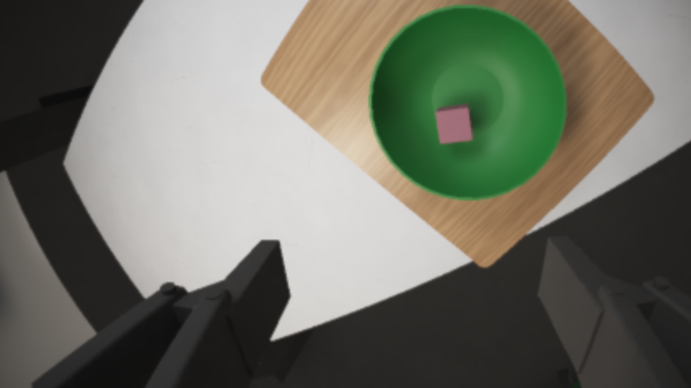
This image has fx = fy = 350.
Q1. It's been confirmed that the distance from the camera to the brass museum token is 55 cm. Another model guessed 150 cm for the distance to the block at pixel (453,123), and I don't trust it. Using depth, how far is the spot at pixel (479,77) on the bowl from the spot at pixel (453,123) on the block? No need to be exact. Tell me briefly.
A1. Roughly 6 cm in a straight line.

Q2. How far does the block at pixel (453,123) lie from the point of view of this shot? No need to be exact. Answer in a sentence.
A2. It's about 32 cm away.

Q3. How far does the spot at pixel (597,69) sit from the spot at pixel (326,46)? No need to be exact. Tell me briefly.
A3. roughly 29 cm

